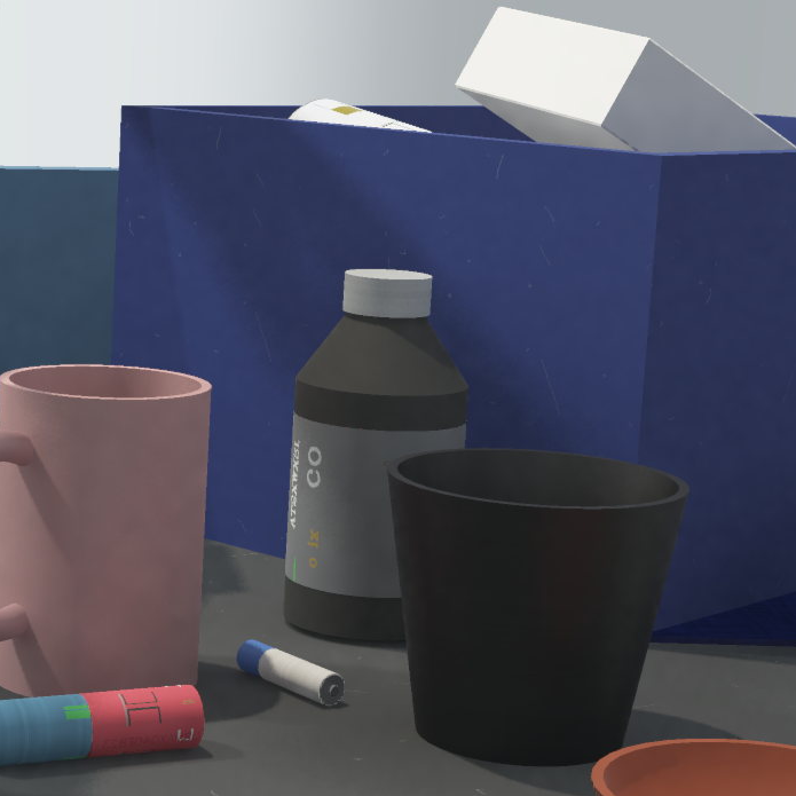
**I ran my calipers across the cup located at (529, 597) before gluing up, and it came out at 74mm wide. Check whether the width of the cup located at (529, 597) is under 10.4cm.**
Yes

